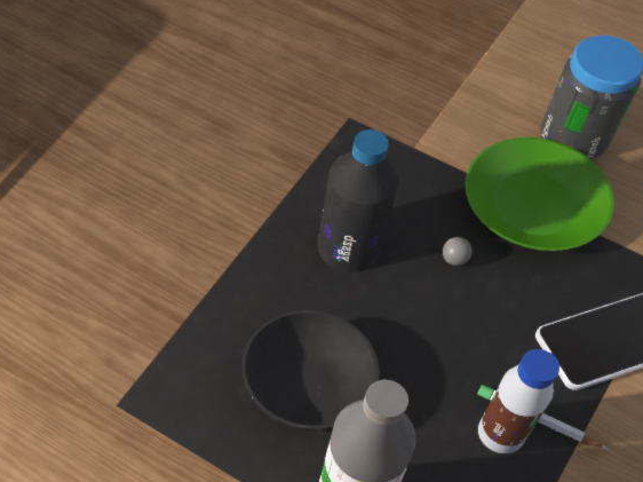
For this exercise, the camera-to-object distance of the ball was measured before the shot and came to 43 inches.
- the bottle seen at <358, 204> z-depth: 39.9 inches.
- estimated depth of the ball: 43 inches.
